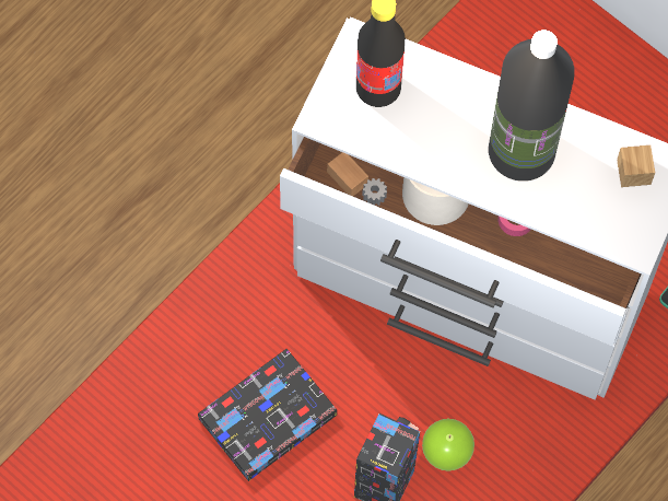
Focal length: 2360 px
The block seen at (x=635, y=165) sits 303cm from the camera.
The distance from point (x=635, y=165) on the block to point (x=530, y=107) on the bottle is 23cm.
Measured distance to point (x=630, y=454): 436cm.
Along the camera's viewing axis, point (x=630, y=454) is 436cm out.
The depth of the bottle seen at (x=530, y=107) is 286cm.
